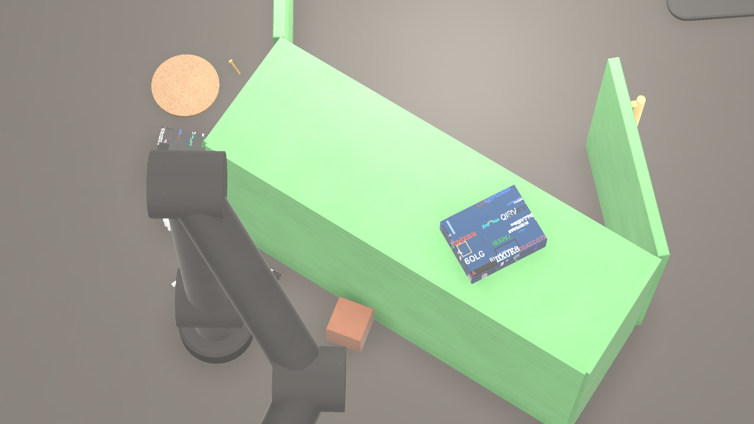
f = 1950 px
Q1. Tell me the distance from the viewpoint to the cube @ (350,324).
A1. 2.45 m.

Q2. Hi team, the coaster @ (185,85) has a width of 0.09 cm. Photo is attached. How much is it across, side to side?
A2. About 0.09 m, going by the photo. Is 0.09 cm a typo?

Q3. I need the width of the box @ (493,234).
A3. 0.1 m.

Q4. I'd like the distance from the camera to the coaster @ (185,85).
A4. 2.62 m.

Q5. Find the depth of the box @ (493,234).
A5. 2.23 m.

